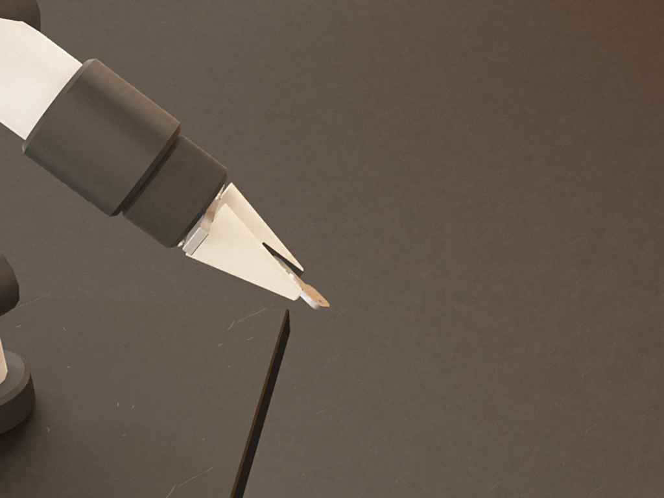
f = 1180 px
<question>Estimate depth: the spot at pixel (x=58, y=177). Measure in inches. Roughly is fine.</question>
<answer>25</answer>
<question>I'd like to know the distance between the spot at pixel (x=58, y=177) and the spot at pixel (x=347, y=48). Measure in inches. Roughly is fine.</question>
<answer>115</answer>
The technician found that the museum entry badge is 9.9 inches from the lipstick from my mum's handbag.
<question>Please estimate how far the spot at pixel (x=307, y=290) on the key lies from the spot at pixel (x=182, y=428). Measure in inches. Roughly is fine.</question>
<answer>13</answer>
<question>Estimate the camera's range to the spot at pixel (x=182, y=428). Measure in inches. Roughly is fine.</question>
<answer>38</answer>
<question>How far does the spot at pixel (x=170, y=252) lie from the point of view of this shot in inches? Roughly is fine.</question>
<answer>100</answer>
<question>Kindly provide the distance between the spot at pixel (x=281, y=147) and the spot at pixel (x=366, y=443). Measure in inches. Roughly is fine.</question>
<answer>45</answer>
